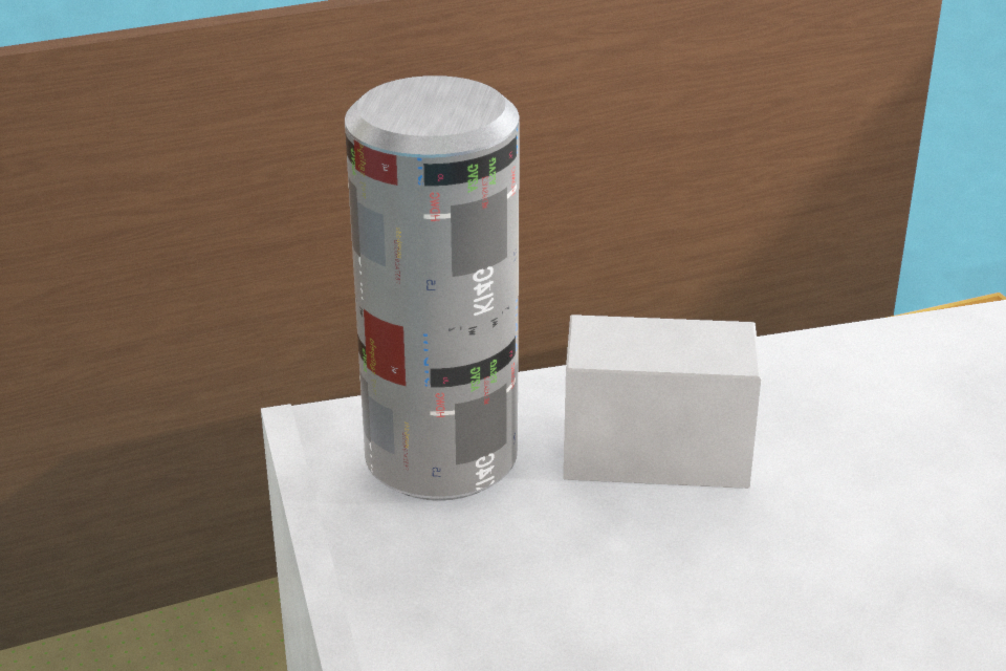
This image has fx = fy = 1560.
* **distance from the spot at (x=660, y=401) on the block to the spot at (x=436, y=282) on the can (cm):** 9
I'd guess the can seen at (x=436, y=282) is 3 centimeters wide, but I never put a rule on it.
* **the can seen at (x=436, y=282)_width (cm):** 5
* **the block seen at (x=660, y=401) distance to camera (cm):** 51
